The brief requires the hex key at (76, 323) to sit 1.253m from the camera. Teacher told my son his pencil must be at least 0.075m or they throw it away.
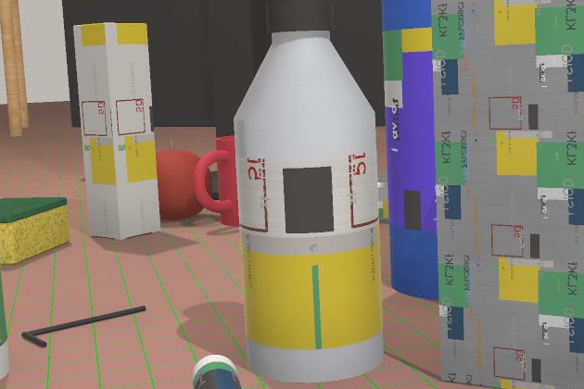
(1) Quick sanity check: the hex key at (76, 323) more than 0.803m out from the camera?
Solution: No.
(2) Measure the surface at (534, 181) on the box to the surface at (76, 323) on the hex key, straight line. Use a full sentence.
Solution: A straight line from the surface at (534, 181) on the box to the surface at (76, 323) on the hex key would be 0.273m long.
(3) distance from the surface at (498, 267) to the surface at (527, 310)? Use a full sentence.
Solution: The distance from the surface at (498, 267) to the surface at (527, 310) is 0.021m.
